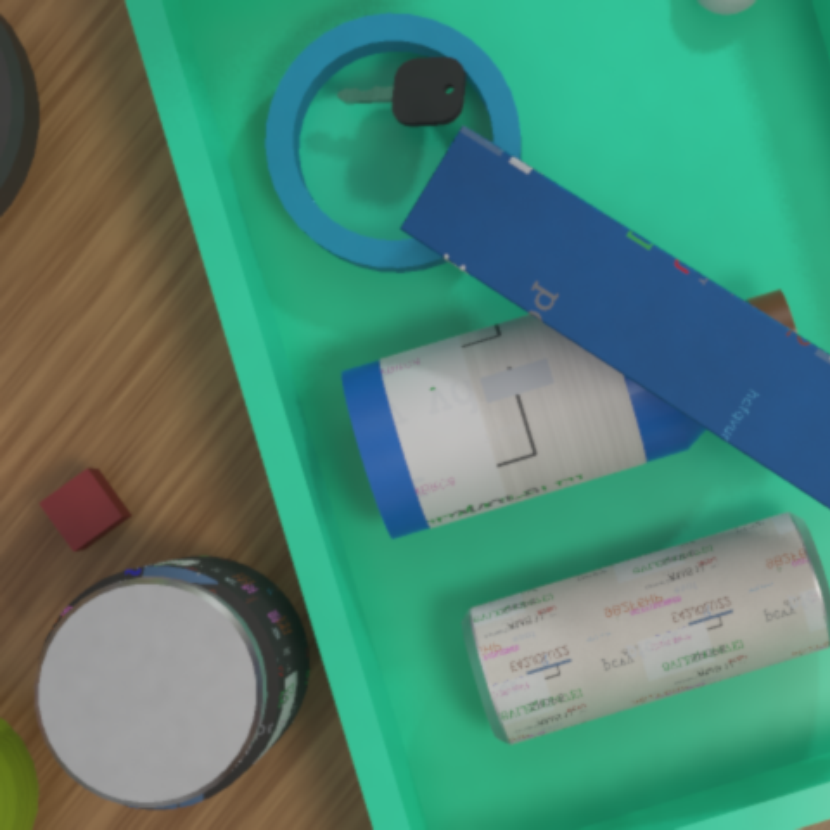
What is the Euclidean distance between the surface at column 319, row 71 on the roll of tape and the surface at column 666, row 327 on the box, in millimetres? 184 mm
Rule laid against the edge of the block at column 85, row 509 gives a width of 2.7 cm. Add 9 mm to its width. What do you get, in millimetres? 36 mm
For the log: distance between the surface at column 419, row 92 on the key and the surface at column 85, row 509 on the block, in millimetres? 215 mm
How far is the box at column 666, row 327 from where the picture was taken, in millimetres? 894 mm
